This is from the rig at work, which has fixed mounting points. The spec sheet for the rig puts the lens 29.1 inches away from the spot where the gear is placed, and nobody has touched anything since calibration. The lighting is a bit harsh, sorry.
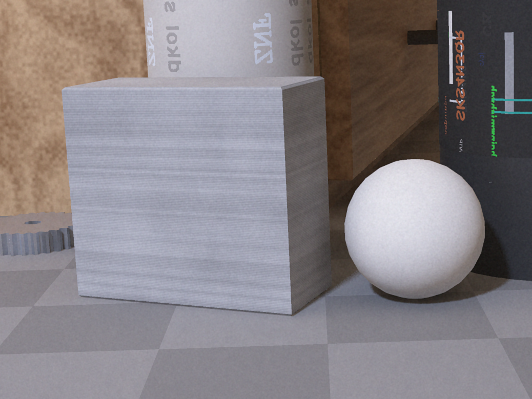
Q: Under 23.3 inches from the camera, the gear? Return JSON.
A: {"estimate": false}
